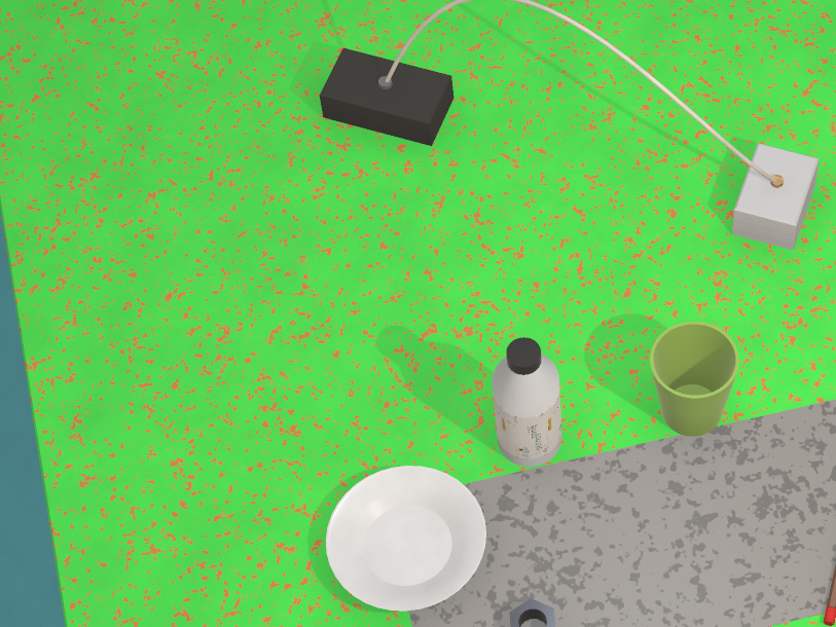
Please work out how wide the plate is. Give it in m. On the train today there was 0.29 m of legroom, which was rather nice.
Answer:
0.14
